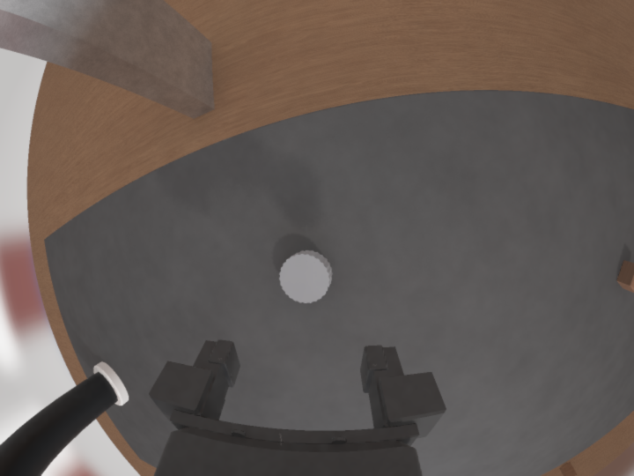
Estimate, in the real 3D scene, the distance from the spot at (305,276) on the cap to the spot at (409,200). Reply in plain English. The direct distance between the spot at (305,276) on the cap and the spot at (409,200) works out to 0.096 metres.
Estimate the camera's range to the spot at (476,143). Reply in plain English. Measured from the camera, the spot at (476,143) is 0.159 metres away.
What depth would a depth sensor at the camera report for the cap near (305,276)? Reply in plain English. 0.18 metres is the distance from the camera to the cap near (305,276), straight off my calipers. The camera is separated from the cap near (305,276) by 0.18 metres.
